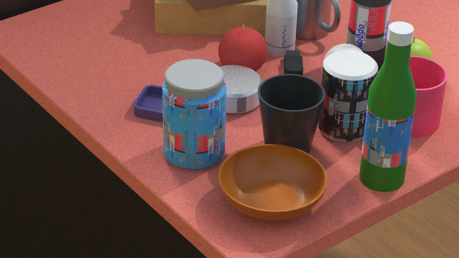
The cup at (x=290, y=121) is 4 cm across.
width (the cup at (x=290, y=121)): 4 cm
